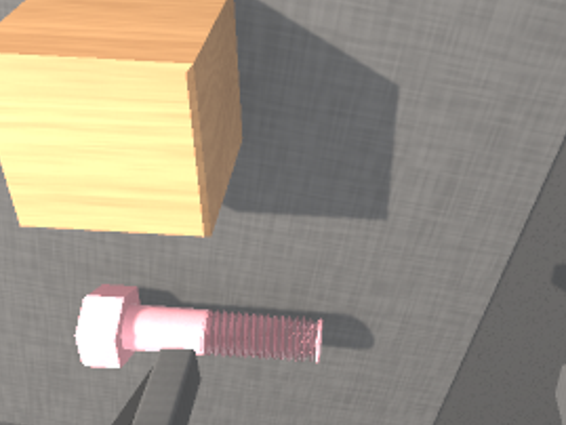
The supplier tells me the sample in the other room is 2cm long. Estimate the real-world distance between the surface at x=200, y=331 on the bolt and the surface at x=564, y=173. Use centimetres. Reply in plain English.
Straight-line distance, the surface at x=200, y=331 on the bolt to the surface at x=564, y=173: 13cm.
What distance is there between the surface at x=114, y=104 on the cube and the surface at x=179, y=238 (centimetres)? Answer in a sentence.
The Euclidean distance from the surface at x=114, y=104 on the cube to the surface at x=179, y=238 measures 9cm.
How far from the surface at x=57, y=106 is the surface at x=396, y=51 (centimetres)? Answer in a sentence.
In the real scene, the surface at x=396, y=51 and the surface at x=57, y=106 are separated by 9cm, point to point.
